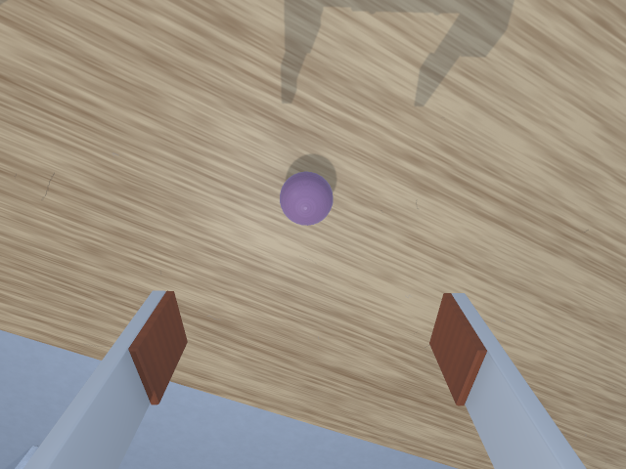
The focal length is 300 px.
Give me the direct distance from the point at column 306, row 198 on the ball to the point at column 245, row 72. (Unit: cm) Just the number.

9.6

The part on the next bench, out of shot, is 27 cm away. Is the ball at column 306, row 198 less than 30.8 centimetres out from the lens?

yes

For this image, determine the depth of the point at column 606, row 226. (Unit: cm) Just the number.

25.1

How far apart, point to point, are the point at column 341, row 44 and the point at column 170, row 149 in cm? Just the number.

14.4

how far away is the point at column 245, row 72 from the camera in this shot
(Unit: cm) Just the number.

20.3

